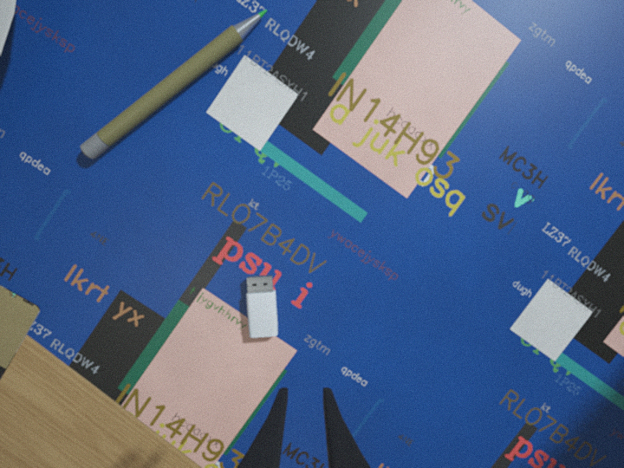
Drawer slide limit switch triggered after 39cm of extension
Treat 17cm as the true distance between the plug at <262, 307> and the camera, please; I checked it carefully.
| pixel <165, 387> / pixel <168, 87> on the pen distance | 14.3cm |
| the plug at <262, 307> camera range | 17cm |
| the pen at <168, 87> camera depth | 15.8cm |
